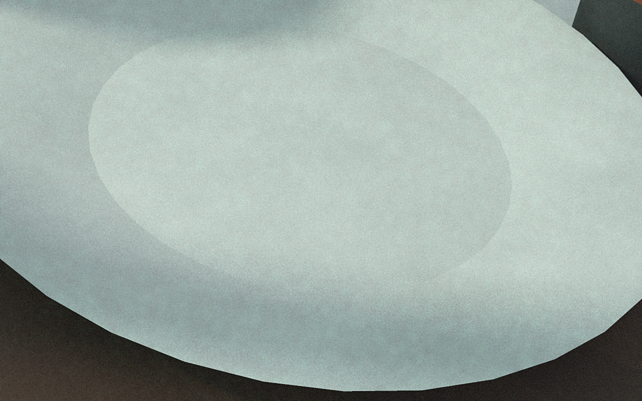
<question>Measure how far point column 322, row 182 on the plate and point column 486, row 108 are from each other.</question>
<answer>3.2 inches</answer>
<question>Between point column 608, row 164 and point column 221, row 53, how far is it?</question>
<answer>5.7 inches</answer>
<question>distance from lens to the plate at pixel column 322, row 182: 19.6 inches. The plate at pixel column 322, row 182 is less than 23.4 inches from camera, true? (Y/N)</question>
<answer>Y</answer>
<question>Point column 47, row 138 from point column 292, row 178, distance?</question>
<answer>3.2 inches</answer>
